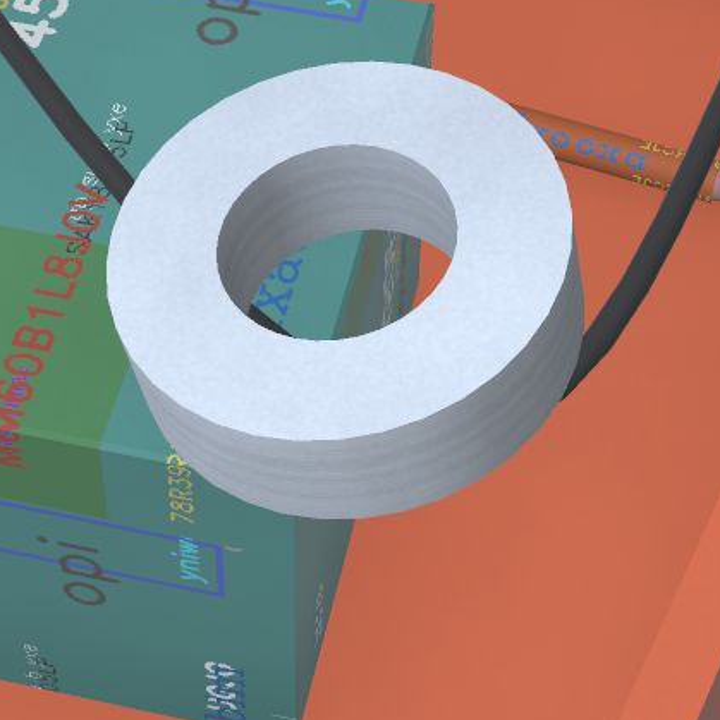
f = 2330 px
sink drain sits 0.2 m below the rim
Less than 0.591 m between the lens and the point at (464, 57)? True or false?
true
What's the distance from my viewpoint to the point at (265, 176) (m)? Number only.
0.313
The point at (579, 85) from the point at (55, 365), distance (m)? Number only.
0.179
